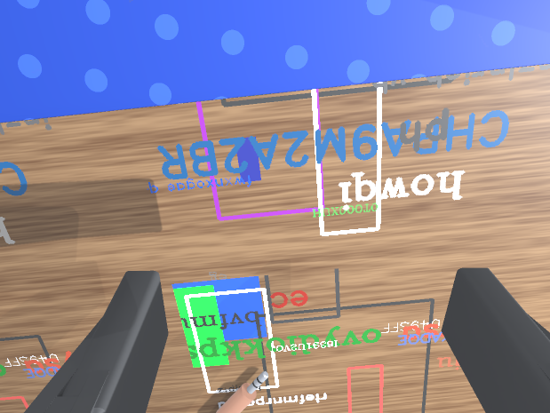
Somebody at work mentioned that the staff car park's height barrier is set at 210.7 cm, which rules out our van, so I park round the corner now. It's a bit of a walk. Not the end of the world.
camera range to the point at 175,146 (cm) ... 14.3
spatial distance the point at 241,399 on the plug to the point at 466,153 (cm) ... 14.7
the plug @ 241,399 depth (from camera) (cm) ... 18.7
